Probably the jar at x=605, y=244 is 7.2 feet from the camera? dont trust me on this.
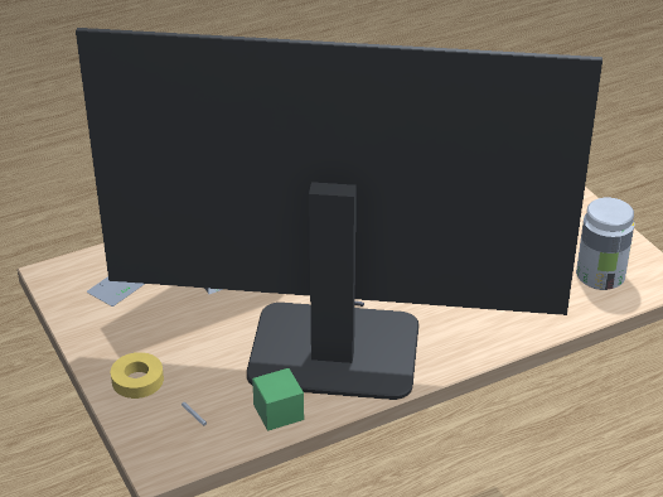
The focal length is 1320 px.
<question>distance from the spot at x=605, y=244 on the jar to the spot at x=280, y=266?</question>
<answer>The vector from the spot at x=605, y=244 on the jar to the spot at x=280, y=266 has a length of 1.5 feet.</answer>
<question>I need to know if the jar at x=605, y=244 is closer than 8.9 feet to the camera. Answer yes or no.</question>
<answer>yes</answer>
